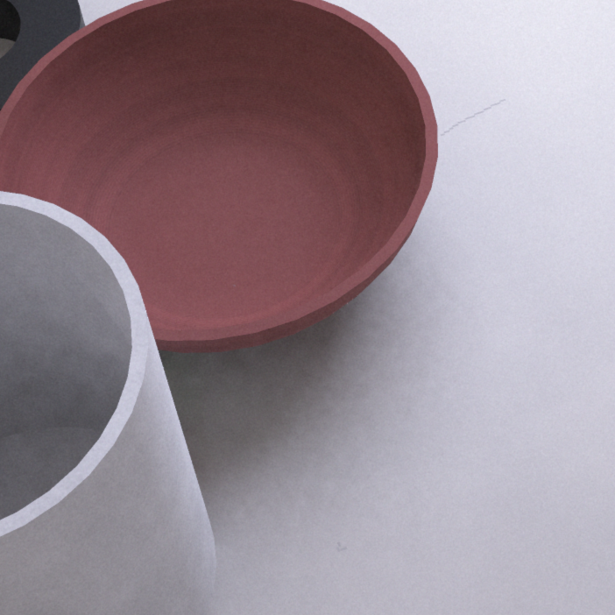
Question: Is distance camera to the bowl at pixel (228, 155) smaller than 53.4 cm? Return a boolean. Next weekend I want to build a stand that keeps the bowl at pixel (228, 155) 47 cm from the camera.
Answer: true

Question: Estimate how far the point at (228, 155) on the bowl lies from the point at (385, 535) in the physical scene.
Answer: The straight-line distance between the point at (228, 155) on the bowl and the point at (385, 535) is 12.1 cm.

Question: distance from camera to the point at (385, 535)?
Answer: The camera depth at the point at (385, 535) is 36.2 cm.

